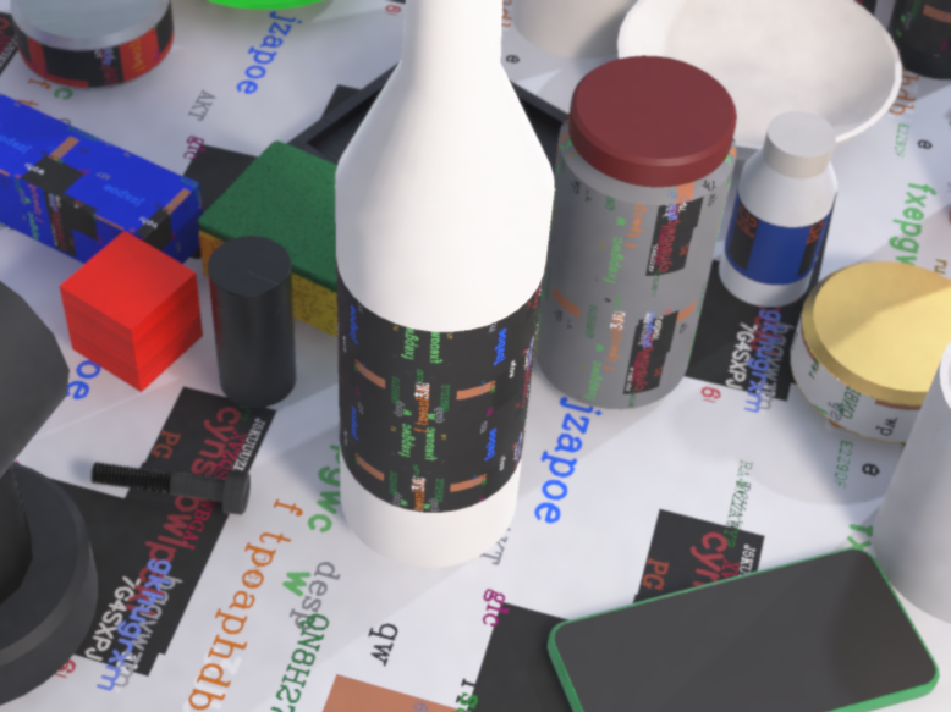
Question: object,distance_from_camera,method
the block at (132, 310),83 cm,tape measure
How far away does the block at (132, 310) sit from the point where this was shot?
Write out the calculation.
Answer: Depth ≈ 83.0 cm (from the question)
So the depth is 83.0 cm.
